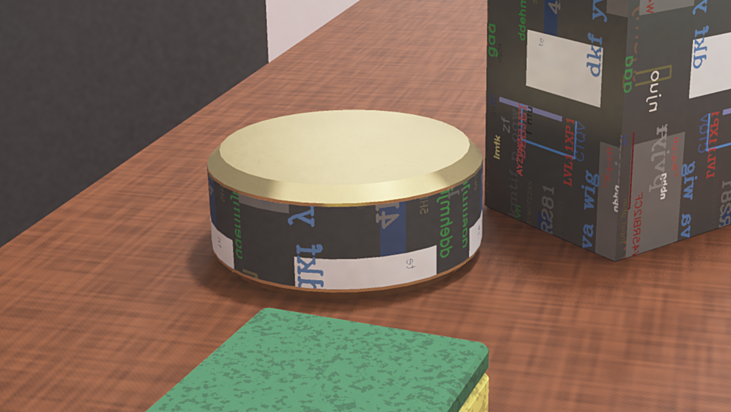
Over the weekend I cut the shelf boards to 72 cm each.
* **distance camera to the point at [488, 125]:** 41.4 cm
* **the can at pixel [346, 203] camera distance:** 34.2 cm
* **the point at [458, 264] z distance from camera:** 36.6 cm
